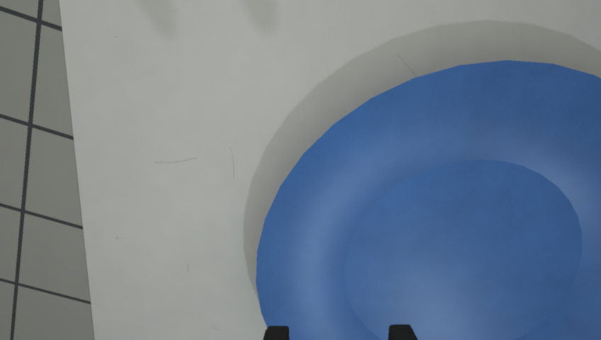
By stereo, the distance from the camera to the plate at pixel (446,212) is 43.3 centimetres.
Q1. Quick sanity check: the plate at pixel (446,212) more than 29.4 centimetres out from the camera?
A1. Yes

